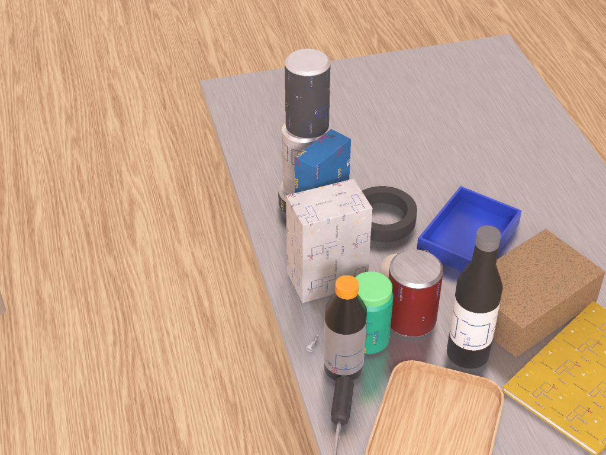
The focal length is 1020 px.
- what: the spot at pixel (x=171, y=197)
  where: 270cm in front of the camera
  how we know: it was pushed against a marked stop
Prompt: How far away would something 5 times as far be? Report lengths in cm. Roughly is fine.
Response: 1350cm.

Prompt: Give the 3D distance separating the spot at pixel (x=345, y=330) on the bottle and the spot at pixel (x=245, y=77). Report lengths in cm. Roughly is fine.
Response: Roughly 74cm.

